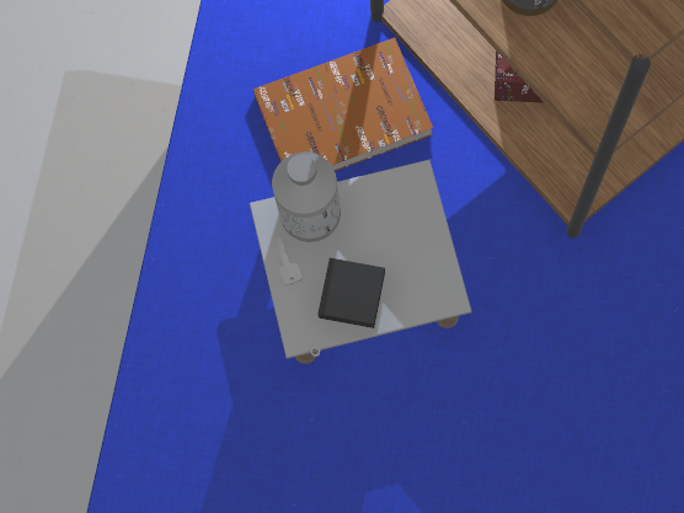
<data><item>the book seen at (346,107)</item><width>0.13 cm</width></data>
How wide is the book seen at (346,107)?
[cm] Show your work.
0.13 cm can't be right, so I'll go by the picture.
Depth ≈ 176.9 cm
Edge pixels: (326, 63), (361, 160)
Size in the image = √((361 - 326)² + (160 - 63)²) = 103 px
Focal length ≈ 1460 px
Physical size = depth × size in the image / focal length = 176.9 × 103 / 1460 = 12.5 cm
